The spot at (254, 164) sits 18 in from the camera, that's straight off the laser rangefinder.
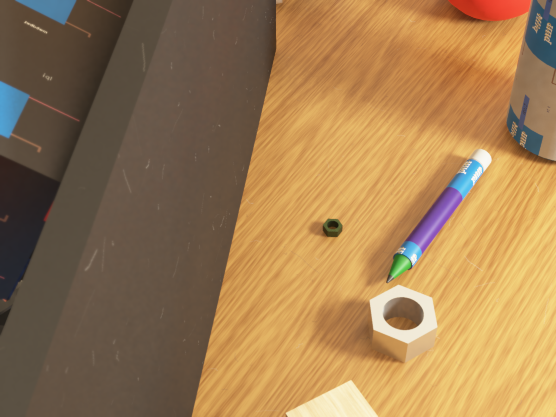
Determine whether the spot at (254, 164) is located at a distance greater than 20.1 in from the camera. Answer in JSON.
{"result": false}
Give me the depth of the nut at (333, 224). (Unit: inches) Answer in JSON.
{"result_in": 17}
